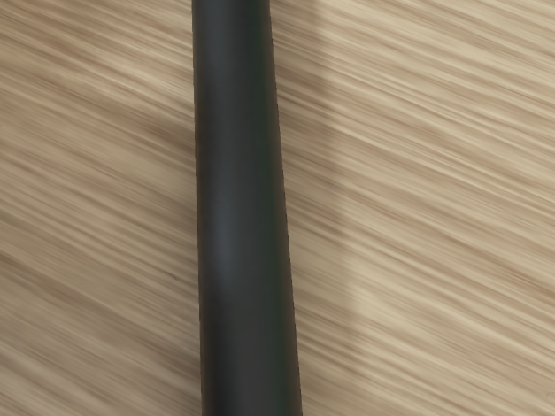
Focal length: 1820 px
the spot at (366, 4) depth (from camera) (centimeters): 60.8
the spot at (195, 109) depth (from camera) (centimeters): 54.1
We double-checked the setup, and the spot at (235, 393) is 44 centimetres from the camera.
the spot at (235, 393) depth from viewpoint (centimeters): 44
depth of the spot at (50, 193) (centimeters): 53.7
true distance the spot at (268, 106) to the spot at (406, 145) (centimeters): 4.7
